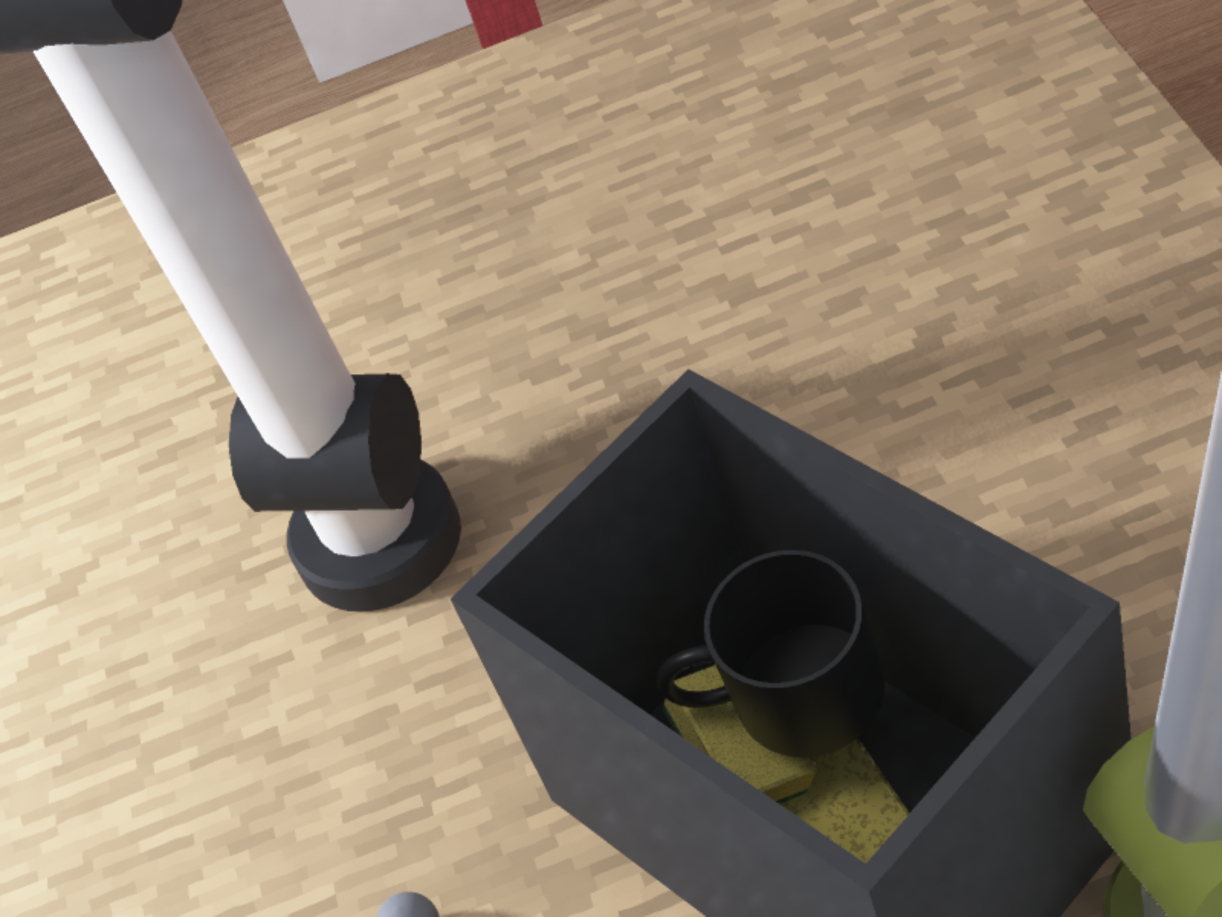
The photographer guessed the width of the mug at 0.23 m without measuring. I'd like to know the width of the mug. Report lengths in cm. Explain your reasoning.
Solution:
Distance from the camera ~ 116.0 cm
Opposite edges: (707, 609), (882, 696)
Size in the image = sqrt((882 - 707)**2 + (696 - 609)**2) = 195 px
Focal length ~ 2030 px
Actual size = distance from the camera * size in the image / focal length = 116.0 * 195 / 2030 = 11.1 cm
